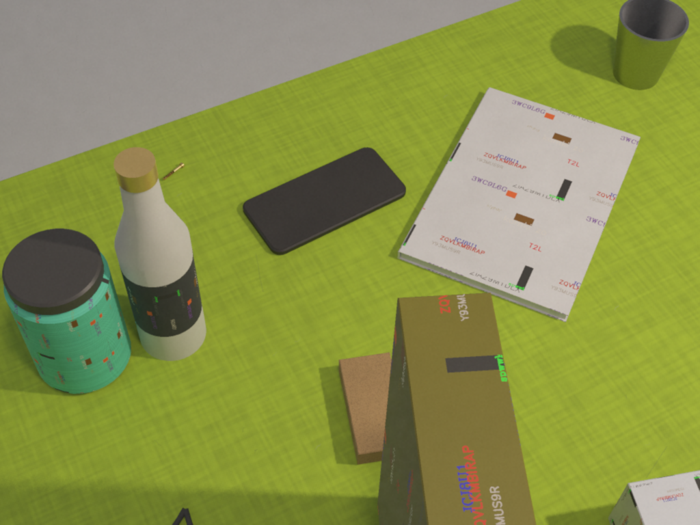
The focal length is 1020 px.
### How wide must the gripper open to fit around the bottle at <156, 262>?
5.8 cm, roughly.

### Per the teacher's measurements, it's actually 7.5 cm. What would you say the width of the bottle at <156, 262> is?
7.5 cm, as you mentioned.

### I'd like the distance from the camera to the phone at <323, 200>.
Depth: 130.6 cm.

